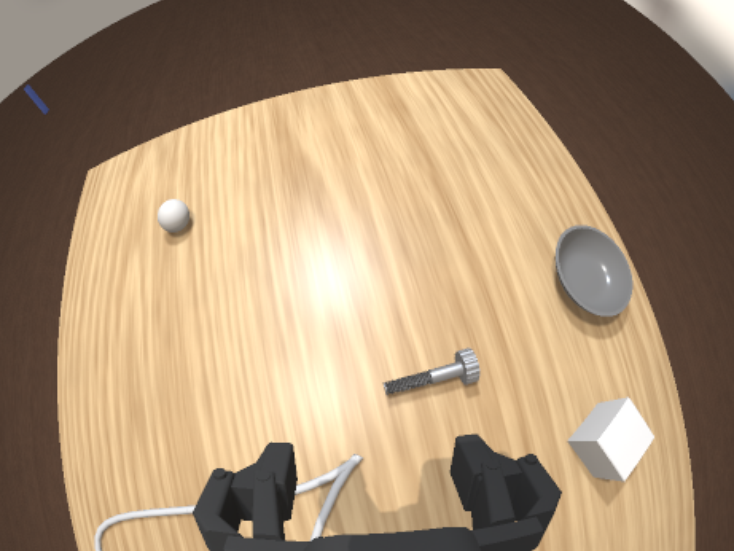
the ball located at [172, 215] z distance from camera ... 26.7 cm.
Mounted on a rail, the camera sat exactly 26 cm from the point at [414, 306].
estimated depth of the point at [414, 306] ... 26 cm.
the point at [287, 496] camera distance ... 9.4 cm.
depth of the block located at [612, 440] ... 17.3 cm.
